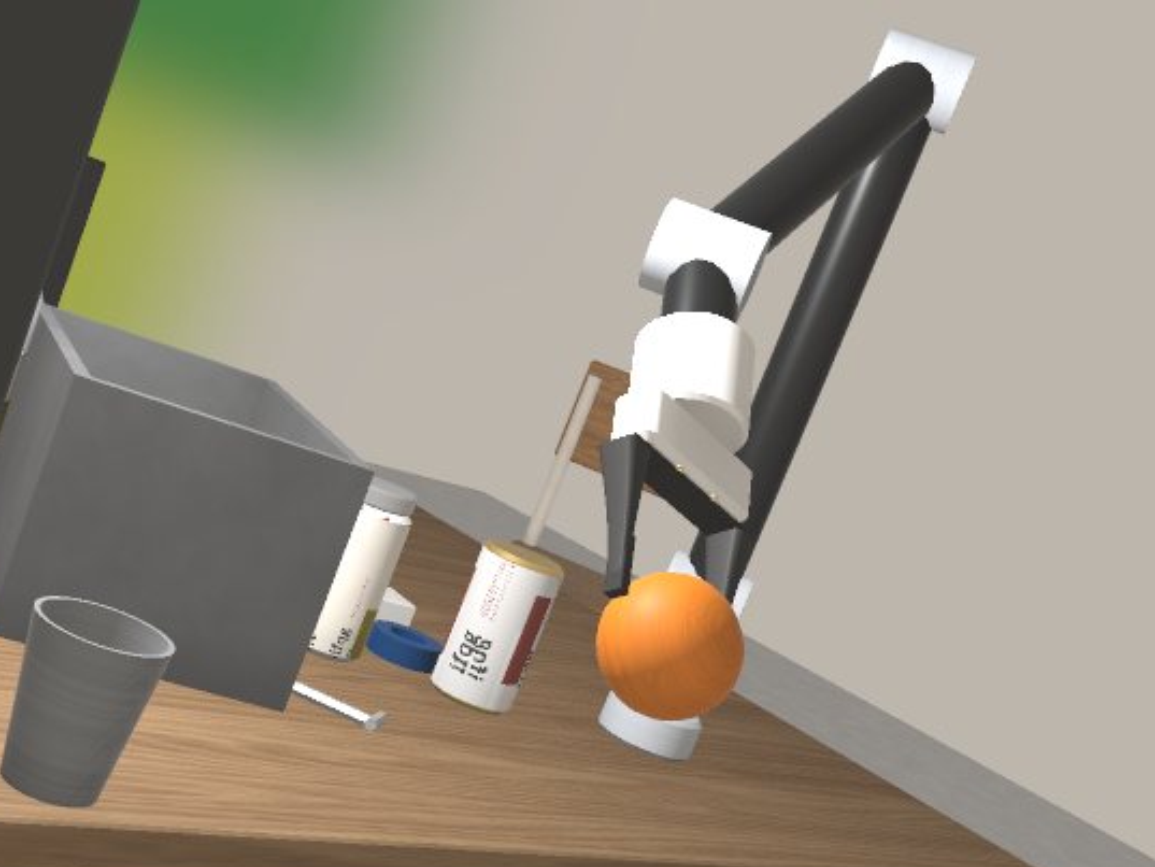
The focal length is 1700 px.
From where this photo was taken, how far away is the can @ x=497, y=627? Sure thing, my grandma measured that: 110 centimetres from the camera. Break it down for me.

Distance from the camera = 110.0 cm (from the question)
So the depth is 110.0 cm.
